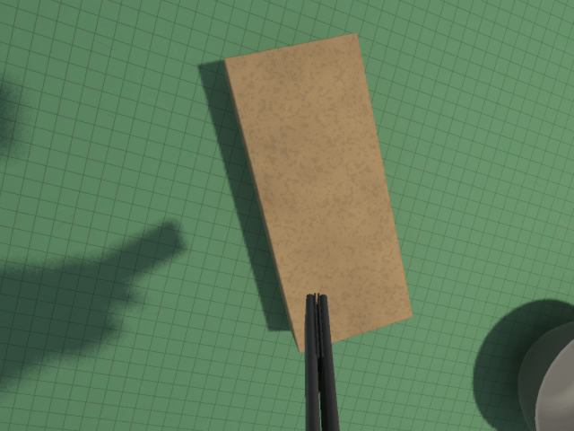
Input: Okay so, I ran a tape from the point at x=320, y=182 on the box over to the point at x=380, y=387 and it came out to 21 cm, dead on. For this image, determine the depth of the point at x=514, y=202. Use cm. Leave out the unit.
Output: 30.6
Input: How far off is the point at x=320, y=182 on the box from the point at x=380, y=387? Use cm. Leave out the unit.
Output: 21
